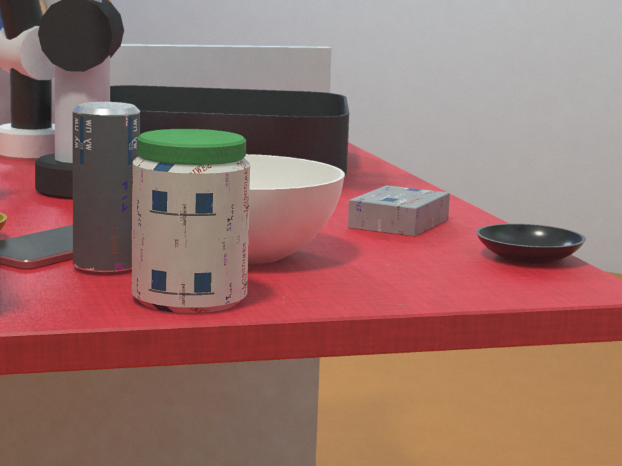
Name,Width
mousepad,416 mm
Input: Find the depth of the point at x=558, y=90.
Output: 3873 mm.
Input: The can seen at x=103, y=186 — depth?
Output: 1072 mm.
